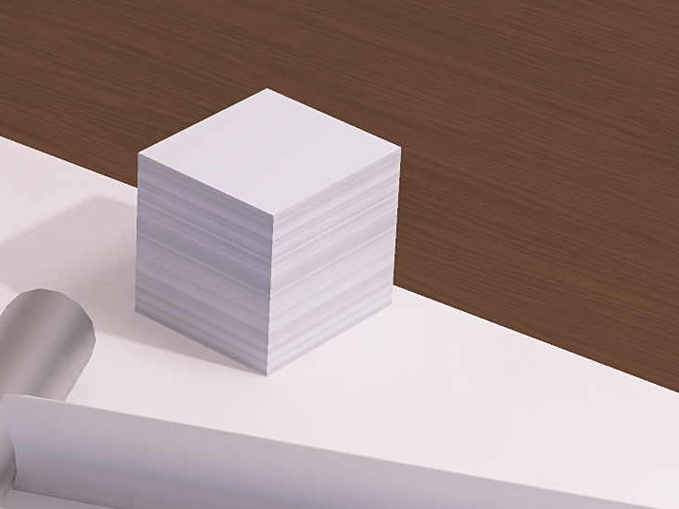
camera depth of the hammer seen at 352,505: 93 centimeters
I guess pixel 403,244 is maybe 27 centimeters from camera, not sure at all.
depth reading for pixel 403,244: 251 centimeters
